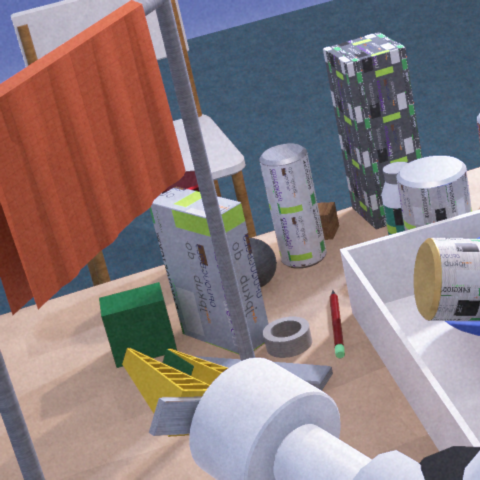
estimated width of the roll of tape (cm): 5
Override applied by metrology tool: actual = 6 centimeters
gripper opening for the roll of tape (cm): 6
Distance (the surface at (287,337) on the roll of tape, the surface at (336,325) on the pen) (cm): 7
